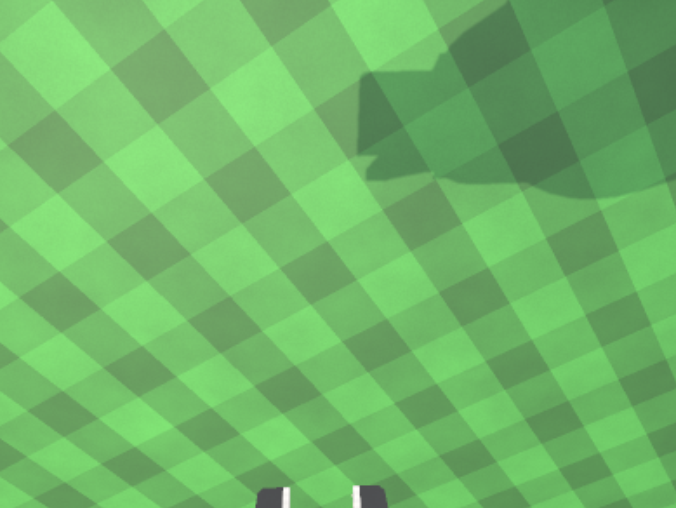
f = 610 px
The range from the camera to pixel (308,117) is 20.7 centimeters.
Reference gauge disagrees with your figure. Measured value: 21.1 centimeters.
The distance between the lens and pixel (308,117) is 21.1 centimeters.
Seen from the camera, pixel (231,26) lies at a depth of 19.3 centimeters.
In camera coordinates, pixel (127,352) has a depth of 26.5 centimeters.
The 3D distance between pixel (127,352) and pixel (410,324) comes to 12.4 centimeters.
